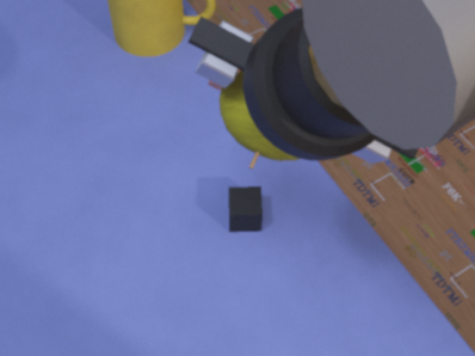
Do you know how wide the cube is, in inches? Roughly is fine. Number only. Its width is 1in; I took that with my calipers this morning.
1
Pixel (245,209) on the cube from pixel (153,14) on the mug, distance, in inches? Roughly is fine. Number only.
8
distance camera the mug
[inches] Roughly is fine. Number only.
26
